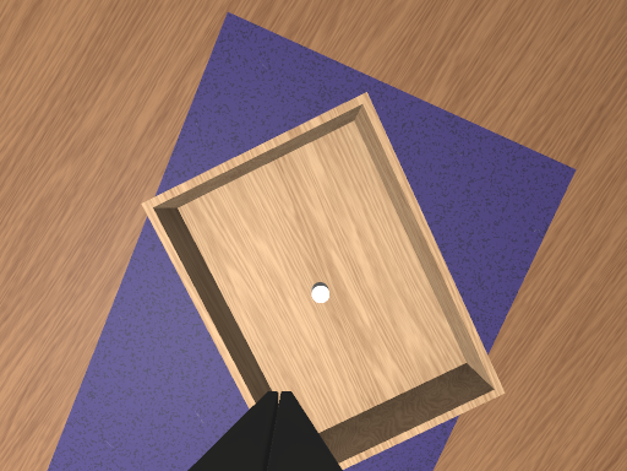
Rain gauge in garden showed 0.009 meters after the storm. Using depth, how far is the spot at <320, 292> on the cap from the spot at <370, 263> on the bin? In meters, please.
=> 0.057
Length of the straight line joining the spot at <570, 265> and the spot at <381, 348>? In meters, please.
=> 0.203
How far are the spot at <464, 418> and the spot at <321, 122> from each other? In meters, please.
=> 0.321
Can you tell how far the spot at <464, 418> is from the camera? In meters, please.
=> 0.341
